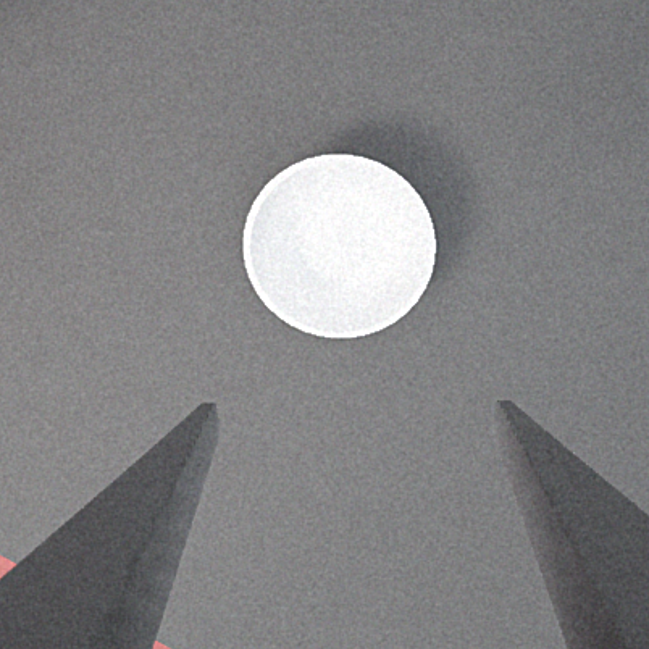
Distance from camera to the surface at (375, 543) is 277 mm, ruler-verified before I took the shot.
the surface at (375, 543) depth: 277 mm.
